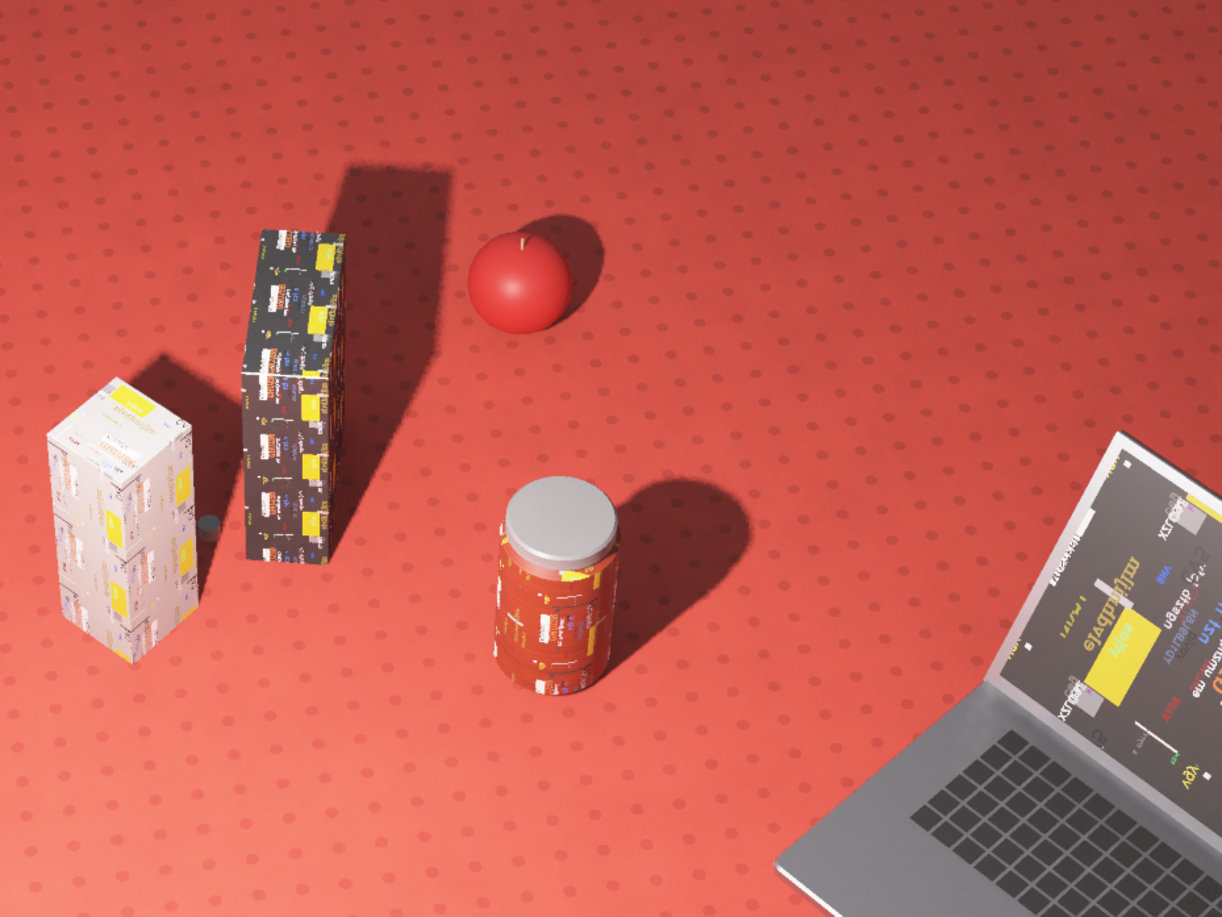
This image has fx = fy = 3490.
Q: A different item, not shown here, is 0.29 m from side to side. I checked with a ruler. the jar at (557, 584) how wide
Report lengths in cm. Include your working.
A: Distance from the camera ≈ 243.8 cm
Opposite edges: (498, 581), (615, 589)
Size in the image = √((615 - 498)² + (589 - 581)²) = 117 px
Real size = distance from the camera × size in the image / focal length = 243.8 × 117 / 3490 = 8.2 cm
